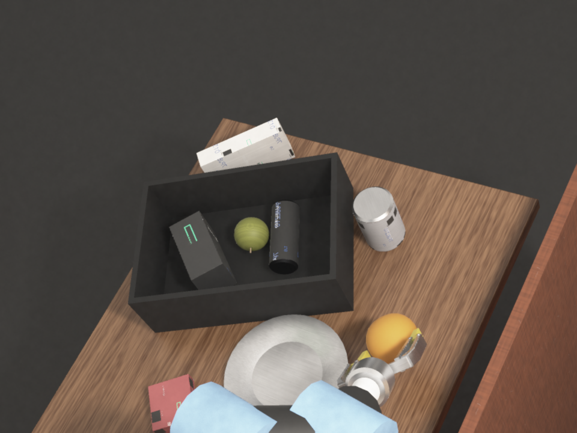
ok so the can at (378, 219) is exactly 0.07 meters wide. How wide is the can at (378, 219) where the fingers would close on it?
Using the given value, 0.07 meters.
